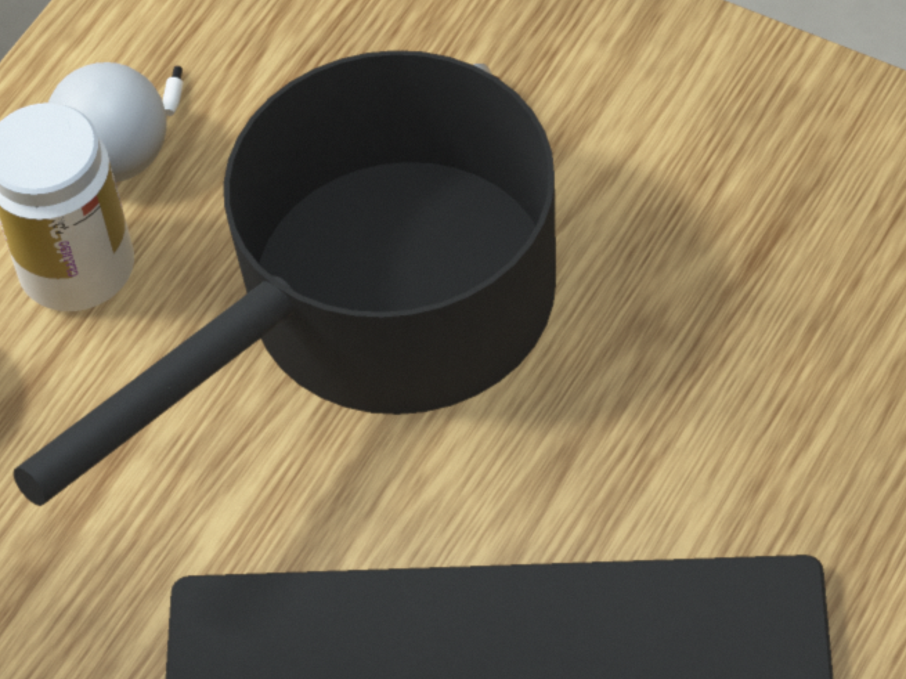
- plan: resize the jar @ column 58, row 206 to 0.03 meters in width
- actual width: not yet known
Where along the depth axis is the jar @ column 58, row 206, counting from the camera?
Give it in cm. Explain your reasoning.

Physical size ~ 6.2 cm
Endpoints: (2, 225), (116, 187)
Size in the image = sqrt((116 - 2)**2 + (225 - 187)**2) = 120 px
Focal length ~ 2830 px
Depth = focal length * physical size / size in the image = 2830 * 6.2 / 120 = 146.2 cm
